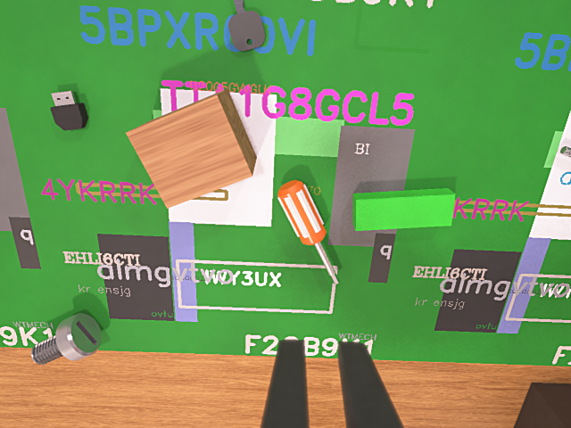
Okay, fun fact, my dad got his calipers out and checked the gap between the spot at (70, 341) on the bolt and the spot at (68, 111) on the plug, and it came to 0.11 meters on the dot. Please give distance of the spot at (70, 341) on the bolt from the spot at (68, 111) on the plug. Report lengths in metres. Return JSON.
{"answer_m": 0.11}

